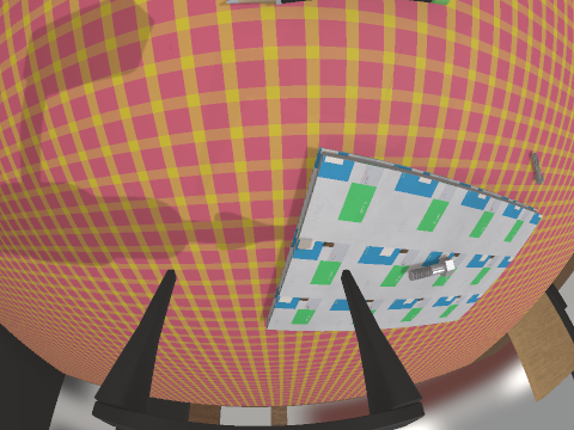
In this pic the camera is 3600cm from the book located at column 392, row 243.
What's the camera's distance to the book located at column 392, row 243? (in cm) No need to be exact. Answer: I think there's been a mix-up: it looks like 15cm, not 3600cm.
